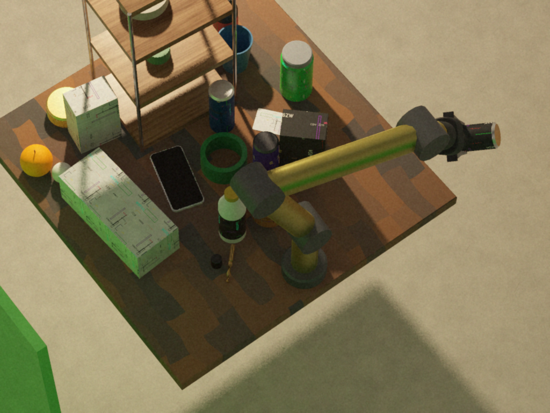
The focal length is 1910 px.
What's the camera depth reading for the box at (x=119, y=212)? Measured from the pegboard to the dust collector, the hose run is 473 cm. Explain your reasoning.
Physical size ≈ 26.4 cm
Edges: (74, 164), (164, 258)
Size in pixels = √((164 - 74)² + (258 - 164)²) = 130 px
Depth = focal length × physical size / size in pixels = 1910 × 26.4 / 130 = 387.9 cm
